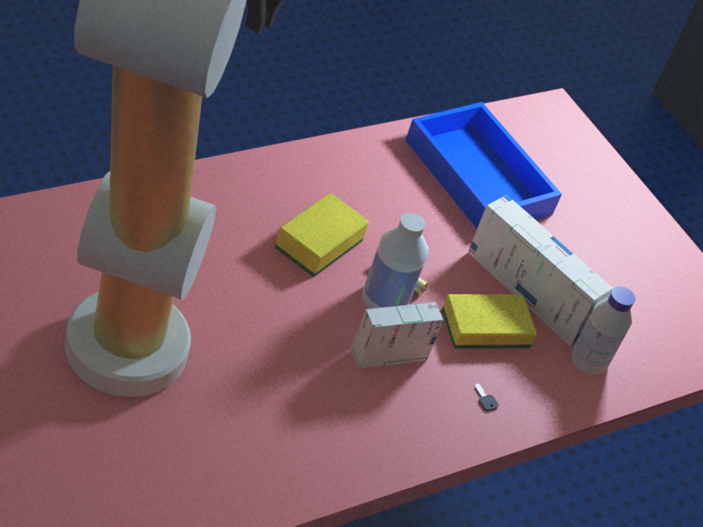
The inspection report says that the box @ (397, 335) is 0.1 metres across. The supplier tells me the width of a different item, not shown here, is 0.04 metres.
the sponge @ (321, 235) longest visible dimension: 0.11 metres.
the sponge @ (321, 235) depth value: 1.86 metres.
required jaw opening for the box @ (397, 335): 0.1 metres.
